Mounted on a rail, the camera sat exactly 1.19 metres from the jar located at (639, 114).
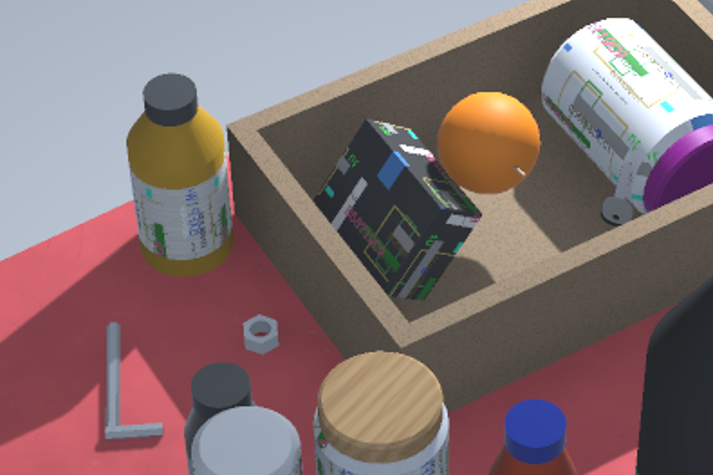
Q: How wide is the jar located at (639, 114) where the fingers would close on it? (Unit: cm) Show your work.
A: Distance from the camera = 119.0 cm (given)
Opposite edges: (593, 162), (686, 76)
Span in pixels = √((686 - 593)² + (162 - 76)²) = 127 px
Focal length ≈ 2380 px
Real span = distance from the camera · span in pixels / focal length = 119.0 · 127 / 2380 = 6.3 cm
